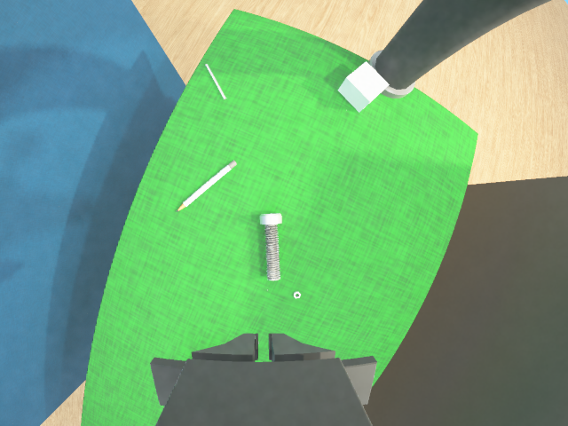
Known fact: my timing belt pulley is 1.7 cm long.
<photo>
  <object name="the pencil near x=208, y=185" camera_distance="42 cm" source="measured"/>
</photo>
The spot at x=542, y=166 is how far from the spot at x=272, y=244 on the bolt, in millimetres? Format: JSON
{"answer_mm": 2194}

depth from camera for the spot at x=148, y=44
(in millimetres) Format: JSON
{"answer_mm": 635}

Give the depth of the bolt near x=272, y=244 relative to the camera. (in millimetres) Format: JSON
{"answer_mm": 414}

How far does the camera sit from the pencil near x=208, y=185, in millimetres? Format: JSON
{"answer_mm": 420}

